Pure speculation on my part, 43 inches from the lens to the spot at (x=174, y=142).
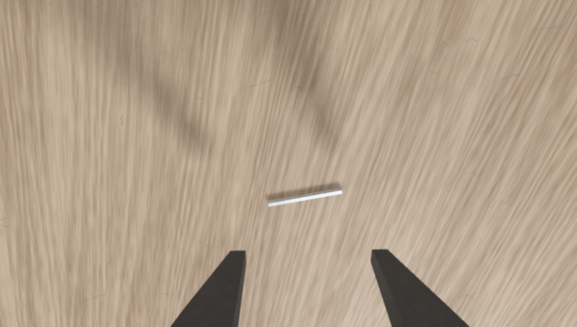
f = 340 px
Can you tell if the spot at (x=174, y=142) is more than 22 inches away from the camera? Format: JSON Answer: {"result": false}
